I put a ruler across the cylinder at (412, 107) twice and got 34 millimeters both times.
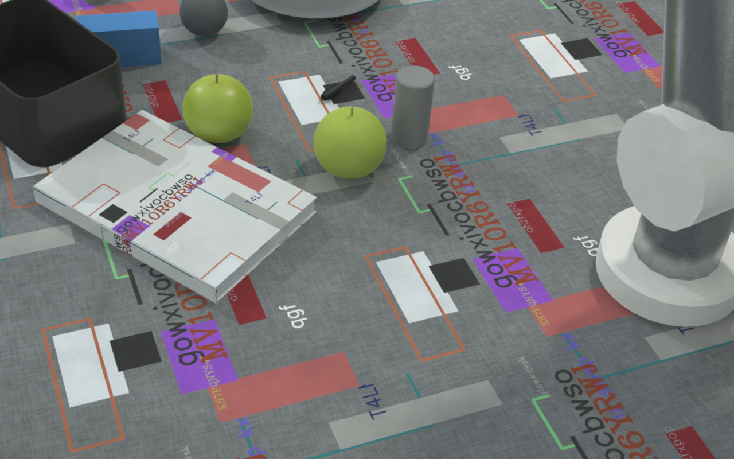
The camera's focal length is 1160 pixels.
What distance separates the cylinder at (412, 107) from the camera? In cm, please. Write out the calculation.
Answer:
Actual span = 3.4 cm (as stated)
Endpoints: (393, 105), (431, 108)
Span in the image = sqrt((431 - 393)**2 + (108 - 105)**2) = 38 px
Distance from the camera = focal length * actual span / span in the image = 1160 * 3.4 / 38 = 103.8 cm
